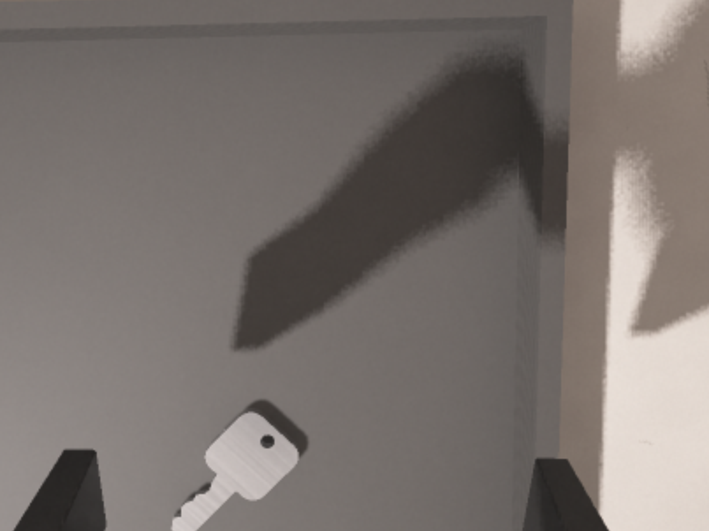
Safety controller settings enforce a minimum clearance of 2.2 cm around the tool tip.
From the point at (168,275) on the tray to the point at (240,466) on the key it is 5.7 cm.
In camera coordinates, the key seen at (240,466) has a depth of 19.8 cm.
